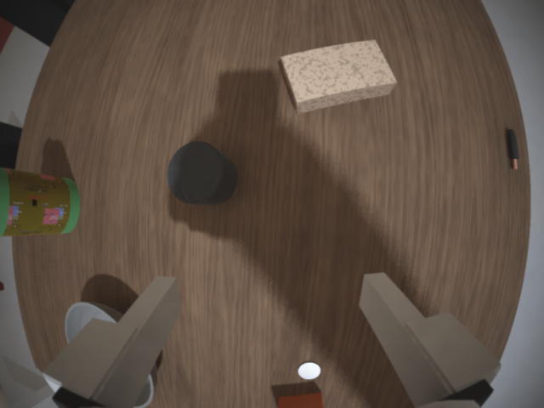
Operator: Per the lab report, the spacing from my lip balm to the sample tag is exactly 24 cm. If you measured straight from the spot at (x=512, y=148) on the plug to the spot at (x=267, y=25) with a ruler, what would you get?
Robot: 27.7 cm
